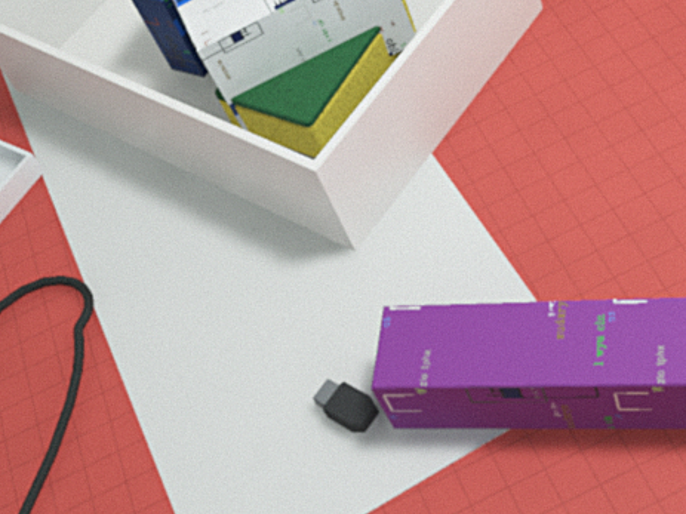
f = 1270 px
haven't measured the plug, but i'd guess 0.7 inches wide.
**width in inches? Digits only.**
0.8

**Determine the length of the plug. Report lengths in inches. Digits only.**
1.3

